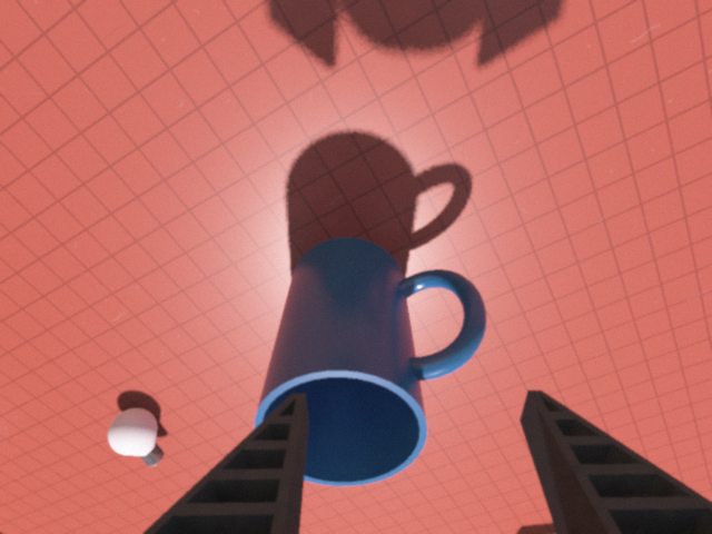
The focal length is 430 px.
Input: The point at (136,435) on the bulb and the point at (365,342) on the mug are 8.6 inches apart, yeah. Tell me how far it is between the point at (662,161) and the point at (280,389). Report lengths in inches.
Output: 8.7 inches
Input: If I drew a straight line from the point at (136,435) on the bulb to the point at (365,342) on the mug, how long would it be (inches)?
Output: 8.6 inches
